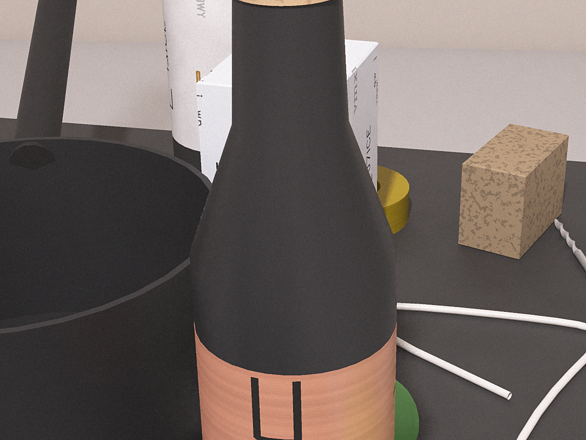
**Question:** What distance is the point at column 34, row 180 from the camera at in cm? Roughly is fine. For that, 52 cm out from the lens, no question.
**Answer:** 52 cm

